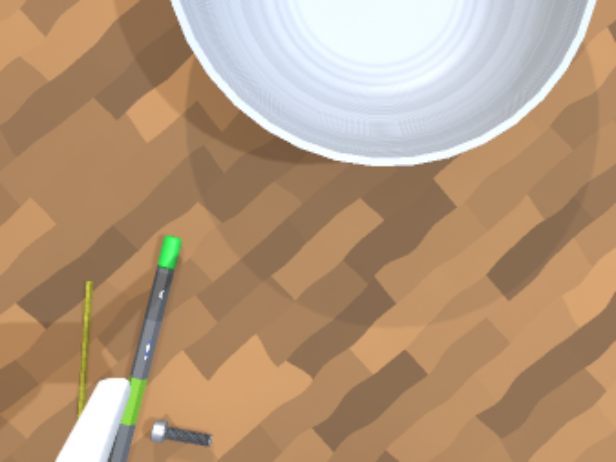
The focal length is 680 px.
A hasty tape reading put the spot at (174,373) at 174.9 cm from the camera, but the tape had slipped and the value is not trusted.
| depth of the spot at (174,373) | 30.3 cm |
